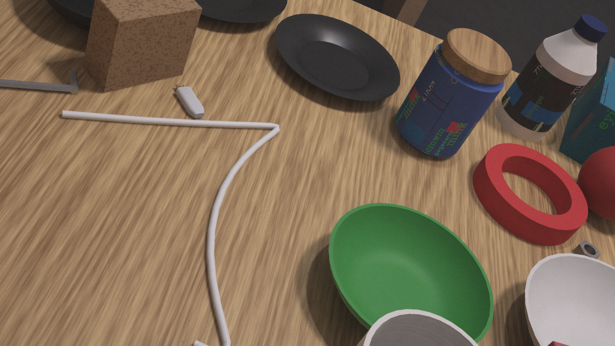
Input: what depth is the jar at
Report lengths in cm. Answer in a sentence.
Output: The distance from the camera to the jar is 61.9 centimeters.
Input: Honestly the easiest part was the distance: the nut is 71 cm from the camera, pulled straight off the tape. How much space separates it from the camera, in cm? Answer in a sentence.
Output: The distance between the lens and the nut is 71 centimeters.
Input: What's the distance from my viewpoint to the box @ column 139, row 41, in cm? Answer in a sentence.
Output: Along the camera's viewing axis, the box @ column 139, row 41 is 60.1 centimeters out.
